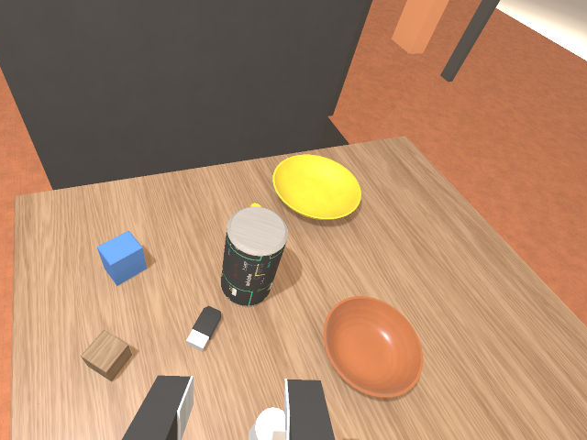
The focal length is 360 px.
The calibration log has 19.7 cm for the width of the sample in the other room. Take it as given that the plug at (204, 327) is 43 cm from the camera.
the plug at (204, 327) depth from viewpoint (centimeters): 43
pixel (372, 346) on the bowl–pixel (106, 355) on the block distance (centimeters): 31.9
